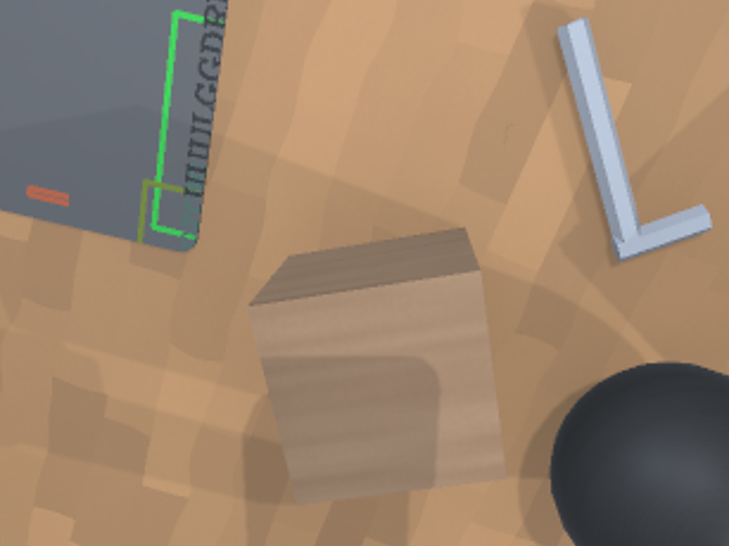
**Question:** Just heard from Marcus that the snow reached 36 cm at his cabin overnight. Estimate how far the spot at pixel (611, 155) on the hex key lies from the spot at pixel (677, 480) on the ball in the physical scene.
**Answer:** 5.4 cm

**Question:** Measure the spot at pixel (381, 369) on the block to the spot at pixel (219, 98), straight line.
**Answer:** 5.7 cm

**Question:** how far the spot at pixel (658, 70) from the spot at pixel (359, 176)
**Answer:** 5.3 cm

